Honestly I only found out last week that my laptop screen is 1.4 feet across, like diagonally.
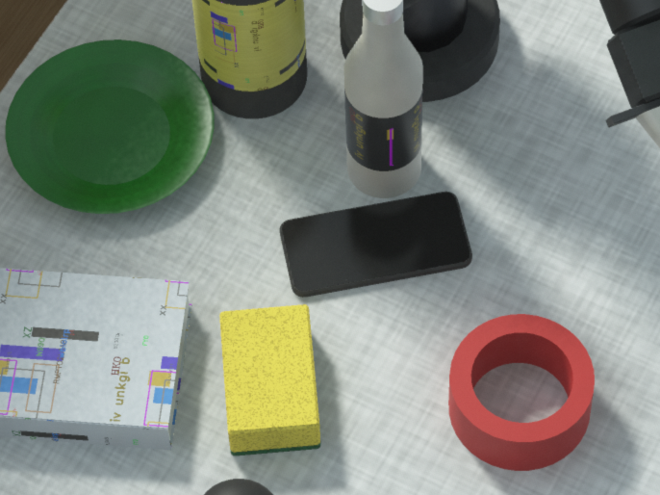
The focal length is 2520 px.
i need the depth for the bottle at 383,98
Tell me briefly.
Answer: Looks like 6.2 feet.
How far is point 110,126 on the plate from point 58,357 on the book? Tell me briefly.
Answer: Close to 0.8 feet.
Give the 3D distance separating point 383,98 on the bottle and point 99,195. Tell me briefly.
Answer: Somewhere around 0.9 feet.
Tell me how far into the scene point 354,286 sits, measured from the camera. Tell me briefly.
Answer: Looks like 6.5 feet.
